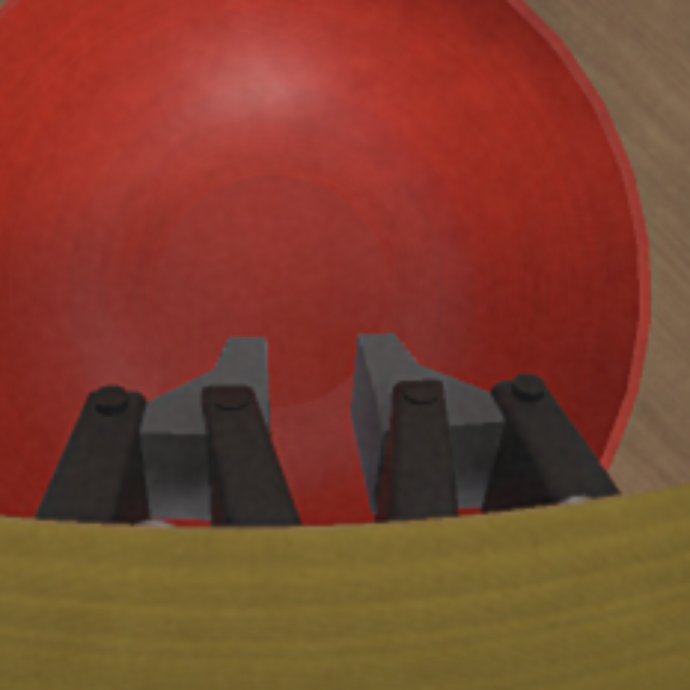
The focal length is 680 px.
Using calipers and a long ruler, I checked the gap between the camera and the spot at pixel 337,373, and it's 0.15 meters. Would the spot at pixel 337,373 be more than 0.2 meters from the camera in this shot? No.
